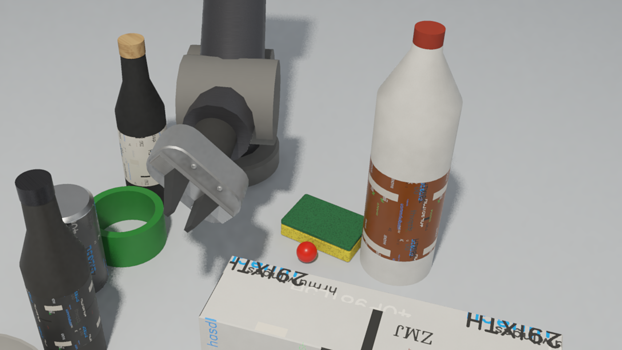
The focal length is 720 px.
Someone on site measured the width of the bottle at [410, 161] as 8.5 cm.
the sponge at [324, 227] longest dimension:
10 cm
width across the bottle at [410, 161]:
8.5 cm
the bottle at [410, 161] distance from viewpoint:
74 cm
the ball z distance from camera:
86.1 cm
